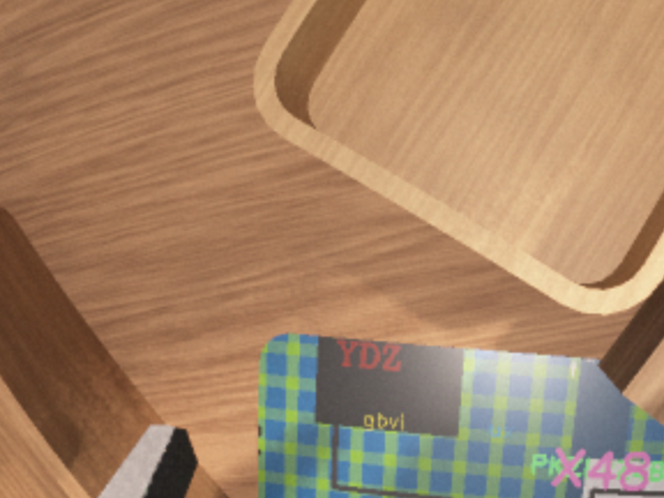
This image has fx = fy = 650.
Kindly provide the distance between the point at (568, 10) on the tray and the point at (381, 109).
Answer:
about 53 millimeters
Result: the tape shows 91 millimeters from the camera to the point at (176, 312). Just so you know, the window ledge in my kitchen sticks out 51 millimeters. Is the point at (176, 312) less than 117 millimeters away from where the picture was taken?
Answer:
yes
